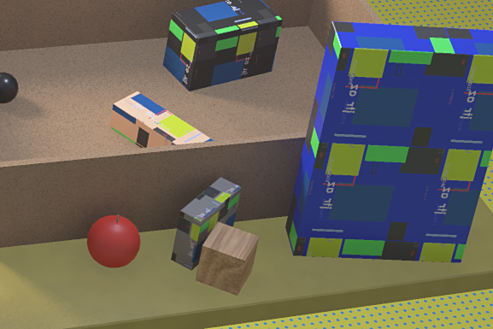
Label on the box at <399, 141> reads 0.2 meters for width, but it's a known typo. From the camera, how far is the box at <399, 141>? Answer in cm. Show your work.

Physical span ≈ 21.8 cm
Opposite edges: (309, 122), (488, 163)
Span in pixels = sqrt((488 - 309)^2 + (163 - 122)^2) = 184 px
Focal length ≈ 2380 px
Distance from the camera = focal length * physical span / span in pixels = 2380 * 21.8 / 184 = 282.0 cm
